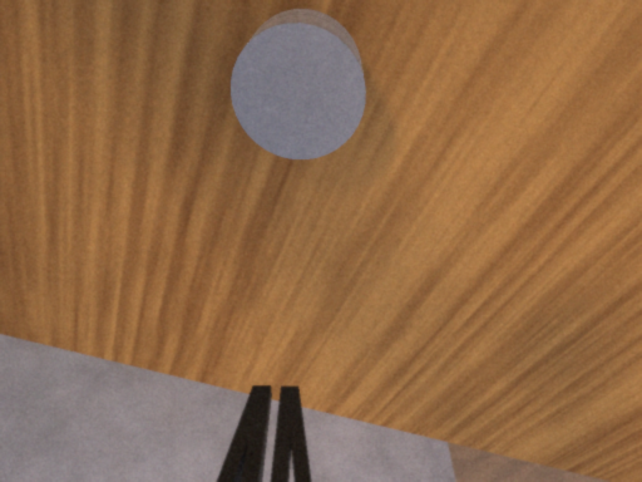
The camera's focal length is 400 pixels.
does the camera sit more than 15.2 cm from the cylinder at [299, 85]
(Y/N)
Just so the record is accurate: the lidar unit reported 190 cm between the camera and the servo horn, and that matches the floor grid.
N
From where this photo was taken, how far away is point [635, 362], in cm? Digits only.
22.9
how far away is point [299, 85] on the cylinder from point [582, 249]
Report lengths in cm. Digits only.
14.7
